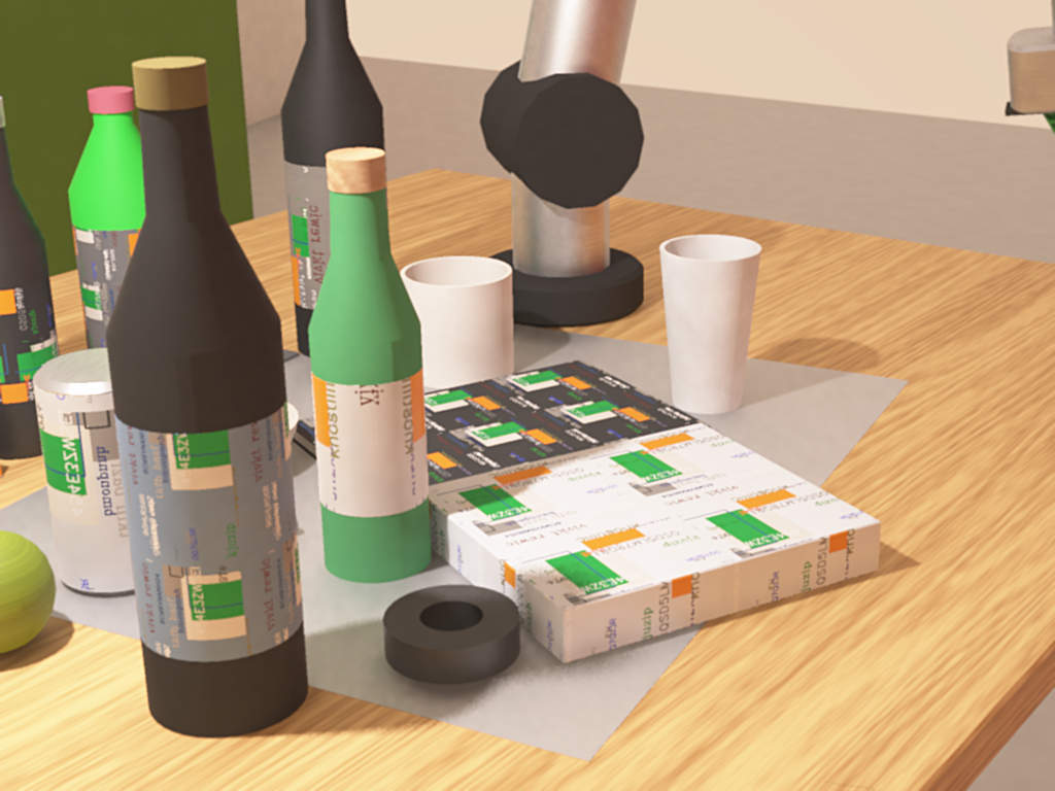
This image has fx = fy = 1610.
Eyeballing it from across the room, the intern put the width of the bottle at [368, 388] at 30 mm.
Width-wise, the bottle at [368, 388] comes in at 58 mm.
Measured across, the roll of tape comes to 67 mm.
